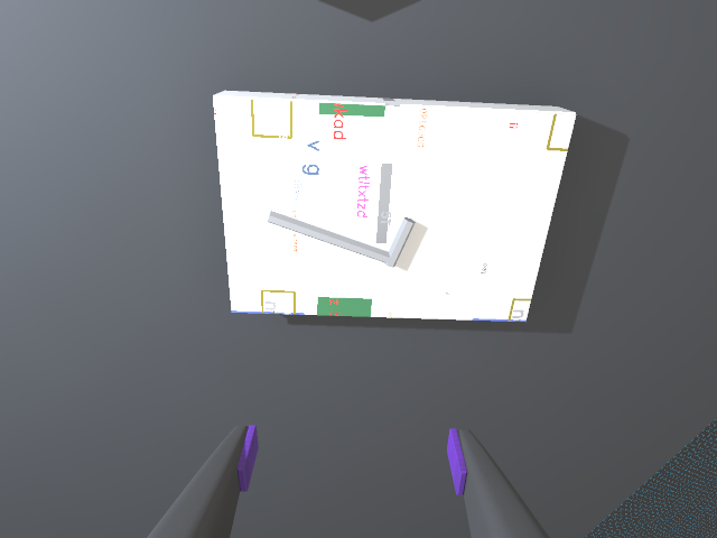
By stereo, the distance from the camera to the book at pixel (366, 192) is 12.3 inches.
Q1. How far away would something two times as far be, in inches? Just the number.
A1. 24.6

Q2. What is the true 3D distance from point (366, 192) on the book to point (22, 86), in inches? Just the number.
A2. 9.4

